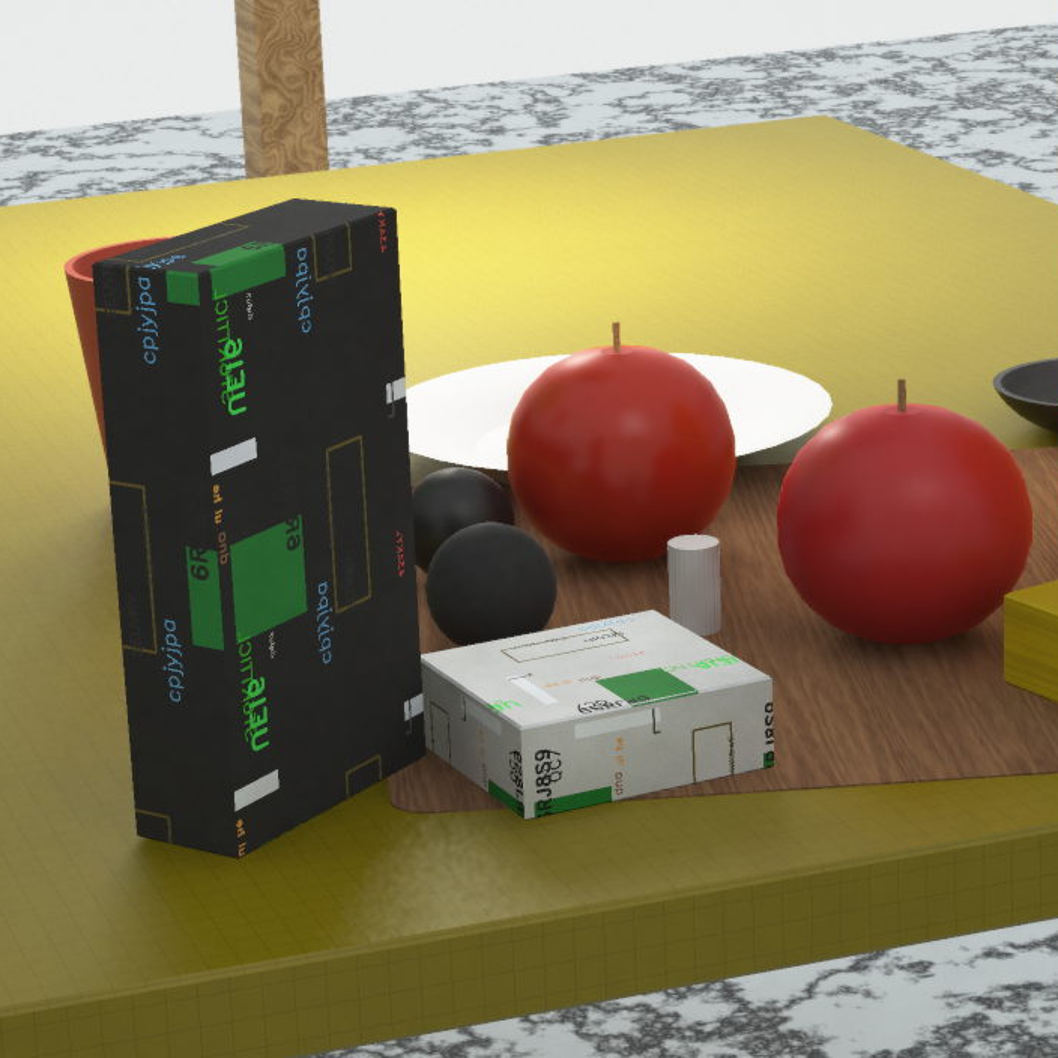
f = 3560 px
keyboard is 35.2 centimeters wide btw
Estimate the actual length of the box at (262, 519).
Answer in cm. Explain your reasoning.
Distance ≈ 101.6 cm
Opposite edges: (242, 215), (289, 830)
Apparent size = √((289 − 242)² + (830 − 215)²) = 617 px
Physical size = distance × apparent size ÷ focal length = 101.6 × 617 ÷ 3560 = 17.6 cm
